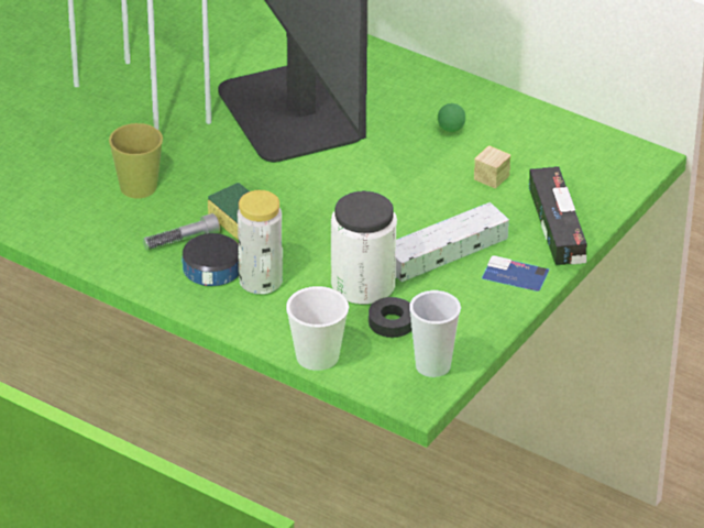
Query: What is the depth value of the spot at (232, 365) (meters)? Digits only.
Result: 4.8
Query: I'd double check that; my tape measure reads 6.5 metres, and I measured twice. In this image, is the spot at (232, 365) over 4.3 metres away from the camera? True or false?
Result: True
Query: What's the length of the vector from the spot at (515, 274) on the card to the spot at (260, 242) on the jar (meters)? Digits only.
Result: 0.5
